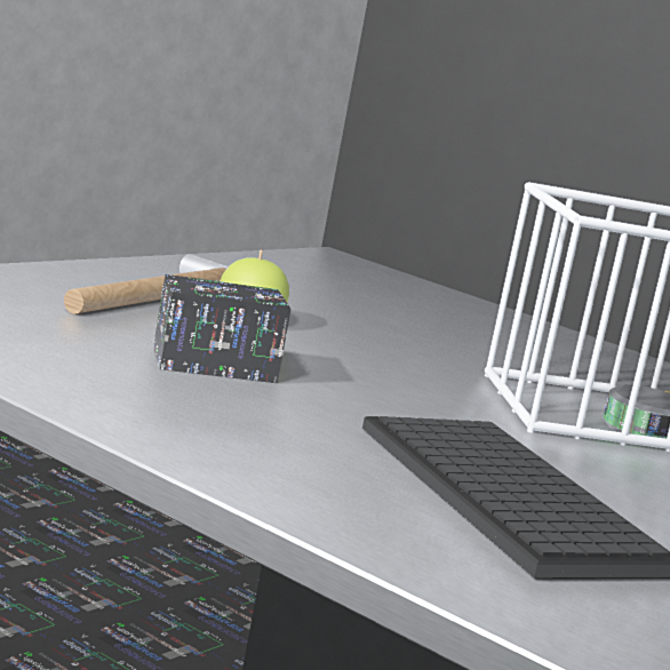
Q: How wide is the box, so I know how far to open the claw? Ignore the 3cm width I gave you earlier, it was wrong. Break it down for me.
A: Depth ≈ 138.0 cm
Edges: (157, 321), (284, 338)
Apparent span = √((284 - 157)² + (338 - 321)²) = 128 px
Focal length ≈ 1510 px
Real span = depth · apparent span / focal length = 138.0 · 128 / 1510 = 11.7 cm
